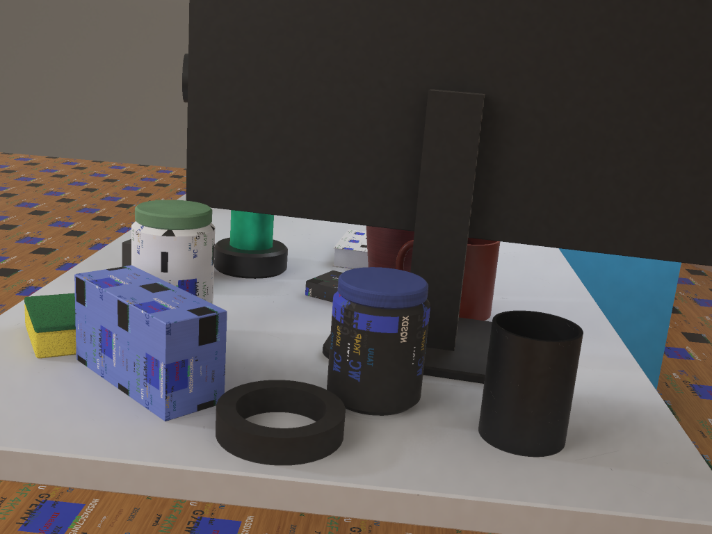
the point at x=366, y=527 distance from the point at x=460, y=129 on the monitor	105.2 cm
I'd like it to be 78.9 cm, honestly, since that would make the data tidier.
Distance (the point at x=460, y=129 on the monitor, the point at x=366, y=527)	105.2 cm
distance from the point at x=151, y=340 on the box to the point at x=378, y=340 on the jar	19.3 cm
